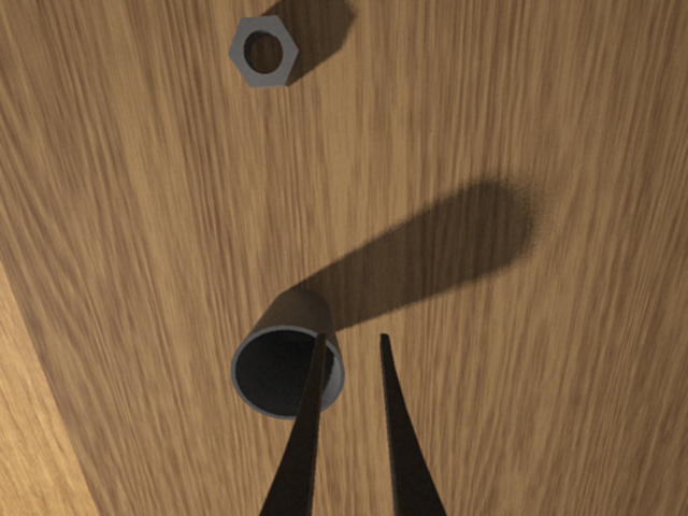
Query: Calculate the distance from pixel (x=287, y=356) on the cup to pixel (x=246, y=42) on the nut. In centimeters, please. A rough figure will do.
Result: 23 cm.
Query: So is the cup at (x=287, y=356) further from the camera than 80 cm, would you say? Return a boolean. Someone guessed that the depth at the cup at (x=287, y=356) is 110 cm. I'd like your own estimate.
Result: False.
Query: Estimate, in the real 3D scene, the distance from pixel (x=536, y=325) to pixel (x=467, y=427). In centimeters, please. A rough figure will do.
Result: 12 cm.
